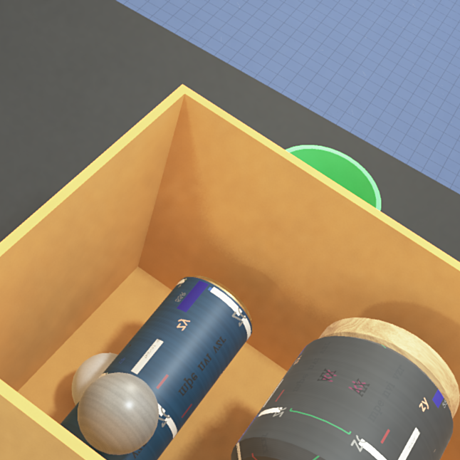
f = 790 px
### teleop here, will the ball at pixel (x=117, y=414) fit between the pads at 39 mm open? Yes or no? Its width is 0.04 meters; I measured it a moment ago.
no

